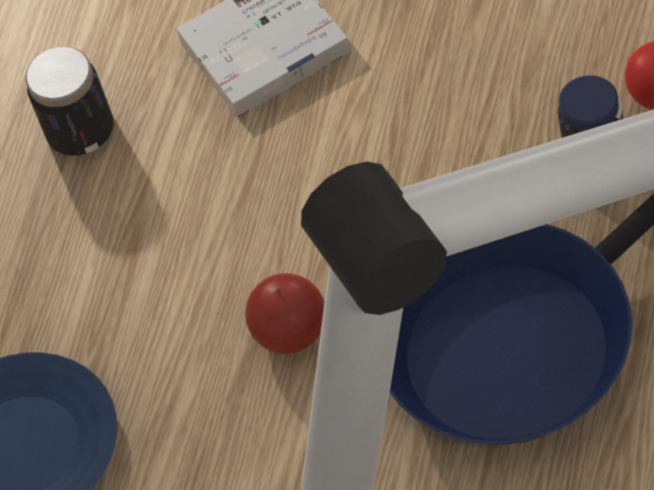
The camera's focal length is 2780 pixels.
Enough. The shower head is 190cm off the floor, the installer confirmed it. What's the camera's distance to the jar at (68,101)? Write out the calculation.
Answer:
Physical span ≈ 6.9 cm
Edges: (35, 114), (101, 87)
Span in pixels = √((101 − 35)² + (114 − 87)²) = 71 px
Distance from the camera = focal length × physical span ÷ span in pixels = 2780 × 6.9 ÷ 71 = 270.2 cm
